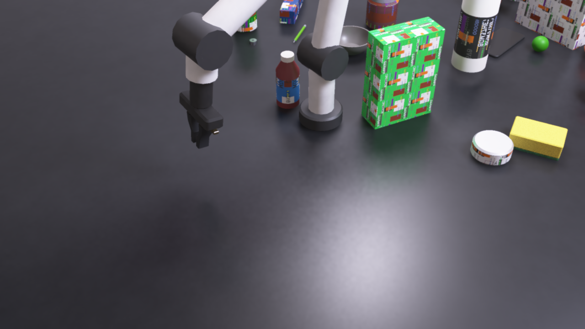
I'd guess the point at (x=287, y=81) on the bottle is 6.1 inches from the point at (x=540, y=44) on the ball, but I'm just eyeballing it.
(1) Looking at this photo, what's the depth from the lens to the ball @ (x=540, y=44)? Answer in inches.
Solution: 64
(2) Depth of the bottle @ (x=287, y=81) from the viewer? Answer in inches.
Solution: 55.7
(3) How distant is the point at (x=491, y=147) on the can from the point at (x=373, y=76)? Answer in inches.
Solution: 11.6
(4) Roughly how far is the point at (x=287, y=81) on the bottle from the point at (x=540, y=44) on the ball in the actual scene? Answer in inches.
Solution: 28
